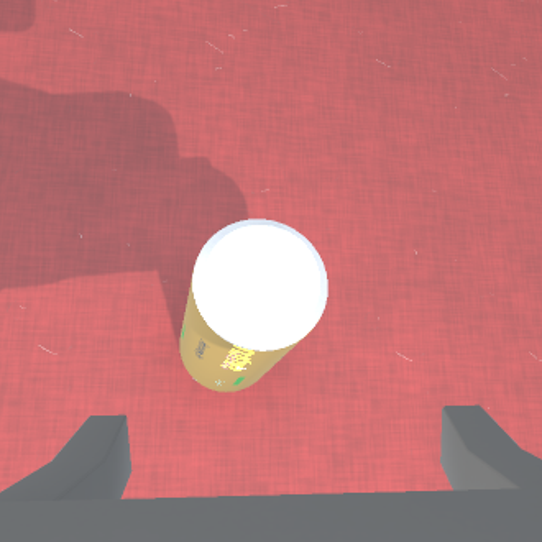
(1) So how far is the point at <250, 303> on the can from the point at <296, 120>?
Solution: About 214 mm
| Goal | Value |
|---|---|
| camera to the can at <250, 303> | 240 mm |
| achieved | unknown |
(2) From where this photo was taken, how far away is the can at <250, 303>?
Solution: About 246 mm
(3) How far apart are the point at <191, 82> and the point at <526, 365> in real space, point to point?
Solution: About 277 mm
